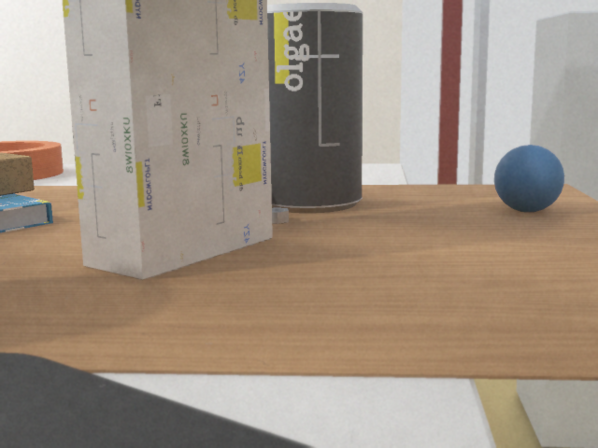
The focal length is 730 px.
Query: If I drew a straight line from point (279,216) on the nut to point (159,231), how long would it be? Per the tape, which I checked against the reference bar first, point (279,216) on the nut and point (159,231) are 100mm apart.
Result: 100mm
